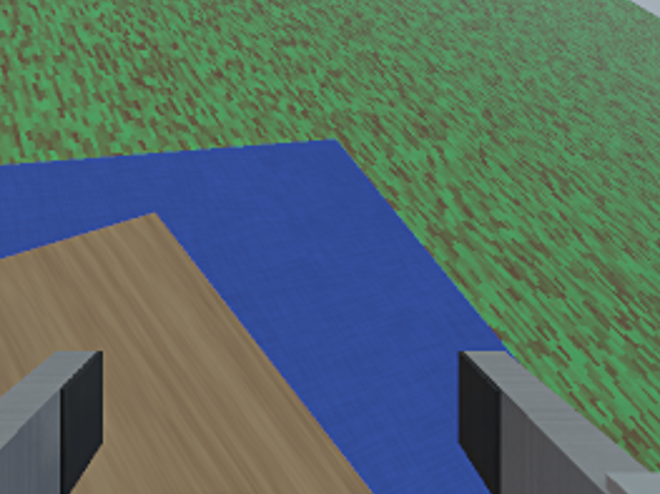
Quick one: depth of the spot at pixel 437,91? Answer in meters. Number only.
2.219
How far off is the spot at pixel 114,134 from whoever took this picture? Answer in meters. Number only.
1.434
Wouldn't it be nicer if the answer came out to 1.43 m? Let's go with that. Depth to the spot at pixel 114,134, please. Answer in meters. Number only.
1.434
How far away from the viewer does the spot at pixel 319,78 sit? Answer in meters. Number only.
1.988
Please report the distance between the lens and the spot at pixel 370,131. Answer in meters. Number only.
1.852
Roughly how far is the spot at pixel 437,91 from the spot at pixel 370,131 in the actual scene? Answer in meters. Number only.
0.511
